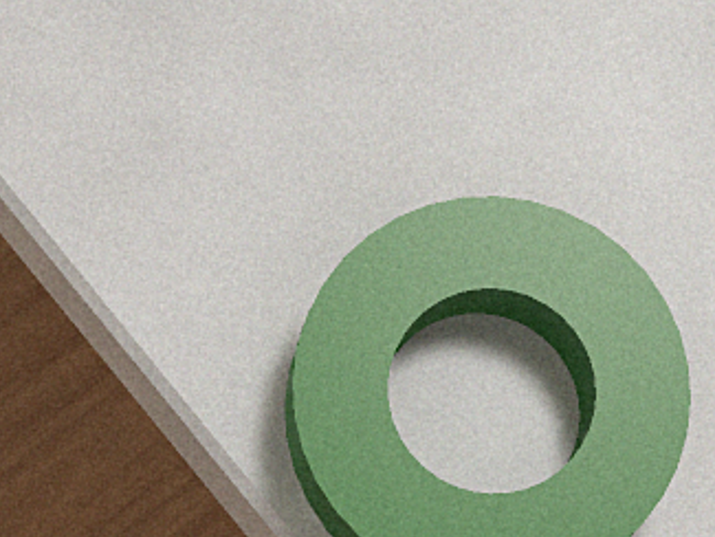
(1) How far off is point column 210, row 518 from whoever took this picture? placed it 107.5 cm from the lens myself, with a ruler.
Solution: 107.5 cm.
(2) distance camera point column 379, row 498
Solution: It's 47.4 cm away.
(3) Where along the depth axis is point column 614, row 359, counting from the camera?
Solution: It's 48 cm away.
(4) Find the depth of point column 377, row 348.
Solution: The depth is 47.8 cm.
